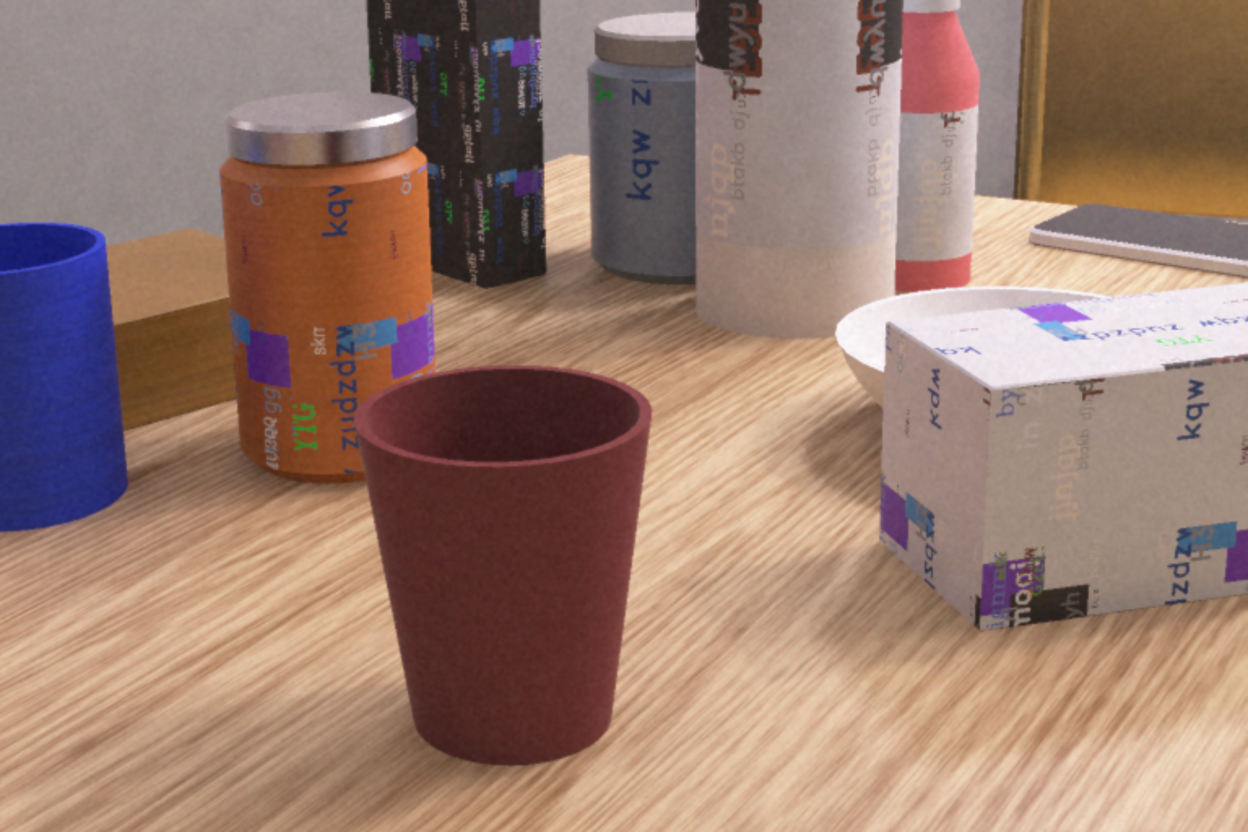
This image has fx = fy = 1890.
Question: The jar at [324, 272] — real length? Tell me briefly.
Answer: About 14 cm, I think.

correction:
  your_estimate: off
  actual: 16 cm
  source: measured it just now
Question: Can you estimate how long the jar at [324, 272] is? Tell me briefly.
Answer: 16 cm end to end.

